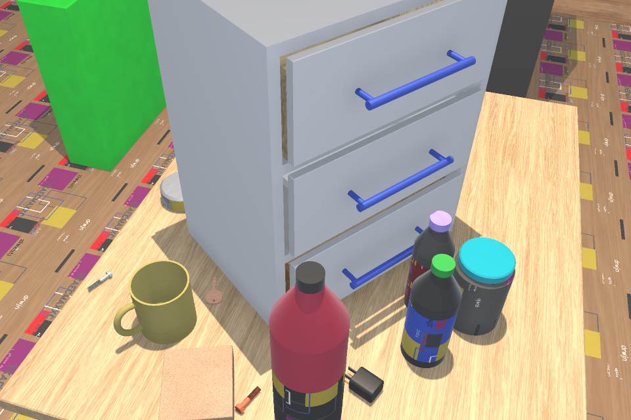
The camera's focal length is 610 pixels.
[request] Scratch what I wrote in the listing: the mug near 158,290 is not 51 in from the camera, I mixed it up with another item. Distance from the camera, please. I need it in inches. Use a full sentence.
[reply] Seen from the camera, the mug near 158,290 lies at a depth of 37.4 in.
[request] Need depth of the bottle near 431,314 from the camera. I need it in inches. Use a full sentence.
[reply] Relative to the camera, the bottle near 431,314 sits at a depth of 31.7 in.
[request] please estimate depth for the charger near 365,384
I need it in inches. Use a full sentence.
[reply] In camera coordinates, the charger near 365,384 has a depth of 33.2 in.
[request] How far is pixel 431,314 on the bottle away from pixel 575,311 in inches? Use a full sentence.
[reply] The vector from pixel 431,314 on the bottle to pixel 575,311 has a length of 12.2 in.
